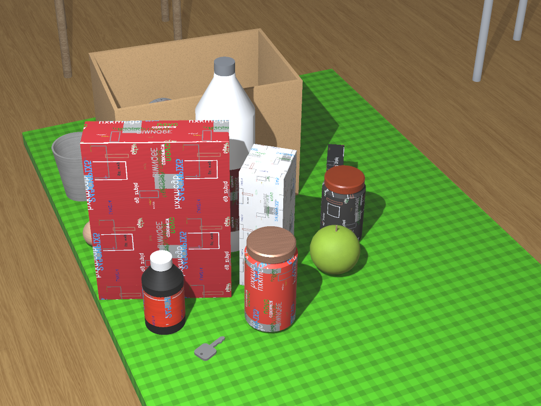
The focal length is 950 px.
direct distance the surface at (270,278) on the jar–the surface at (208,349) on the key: 0.14 metres.
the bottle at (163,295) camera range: 1.3 metres.
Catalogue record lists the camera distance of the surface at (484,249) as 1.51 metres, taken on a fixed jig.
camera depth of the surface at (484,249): 1.51 metres.
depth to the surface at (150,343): 1.33 metres.
